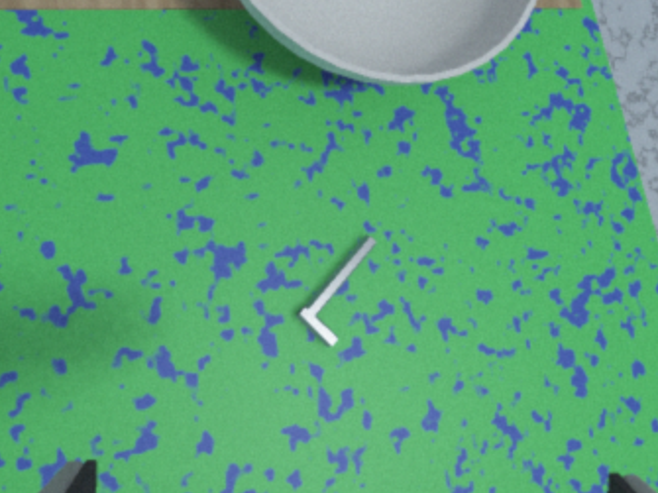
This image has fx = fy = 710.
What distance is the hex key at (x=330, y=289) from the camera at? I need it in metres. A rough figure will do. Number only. 0.32
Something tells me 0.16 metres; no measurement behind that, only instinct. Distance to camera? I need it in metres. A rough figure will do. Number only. 0.32
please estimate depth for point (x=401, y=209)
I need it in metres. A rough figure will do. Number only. 0.35
